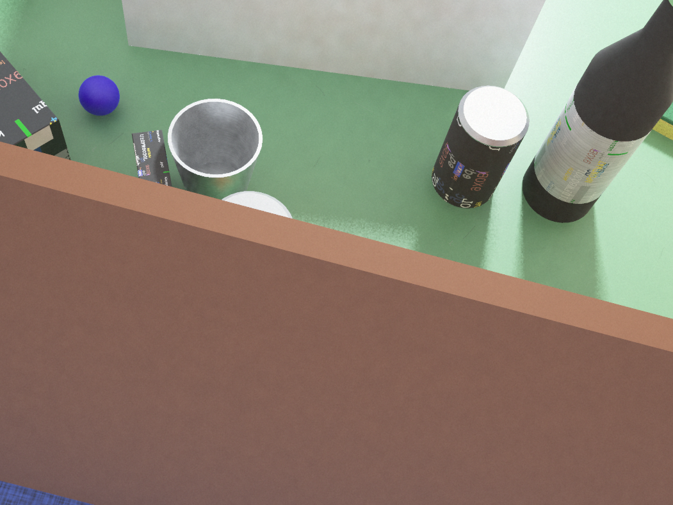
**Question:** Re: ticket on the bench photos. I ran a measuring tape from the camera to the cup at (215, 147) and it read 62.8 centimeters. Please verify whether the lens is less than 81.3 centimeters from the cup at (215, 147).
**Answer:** yes

